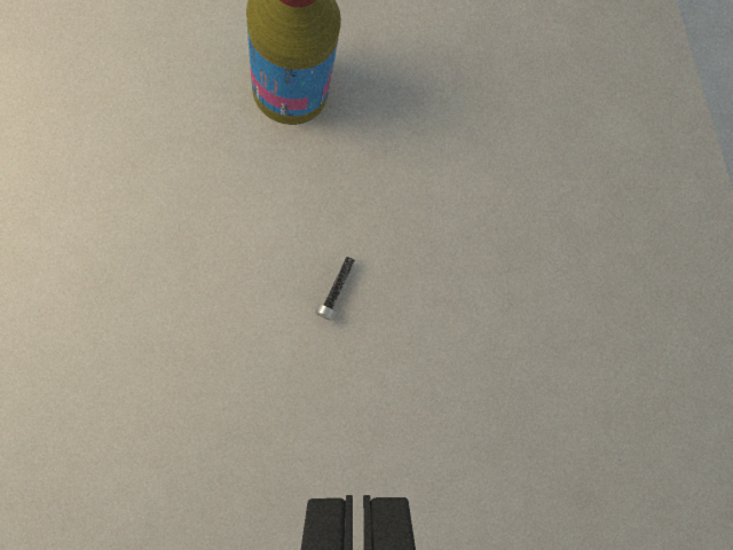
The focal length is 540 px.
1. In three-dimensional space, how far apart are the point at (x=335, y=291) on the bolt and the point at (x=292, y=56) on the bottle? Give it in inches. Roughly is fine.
Estimated: 6 inches.
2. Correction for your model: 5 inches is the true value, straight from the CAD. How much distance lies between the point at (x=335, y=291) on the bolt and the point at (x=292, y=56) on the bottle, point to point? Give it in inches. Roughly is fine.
According to the information above, 5 inches.
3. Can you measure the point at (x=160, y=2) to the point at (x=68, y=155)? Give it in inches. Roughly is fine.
I get 4 inches.
